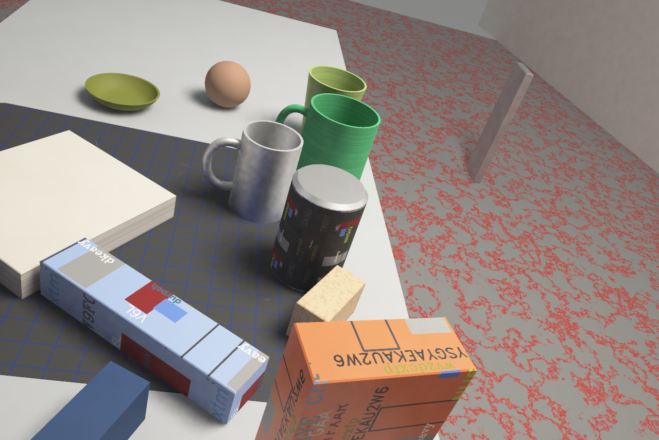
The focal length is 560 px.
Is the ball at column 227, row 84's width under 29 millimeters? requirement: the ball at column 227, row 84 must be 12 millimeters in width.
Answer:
Nope
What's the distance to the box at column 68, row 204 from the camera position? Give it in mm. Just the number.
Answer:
526
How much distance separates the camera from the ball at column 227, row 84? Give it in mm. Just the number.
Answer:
797
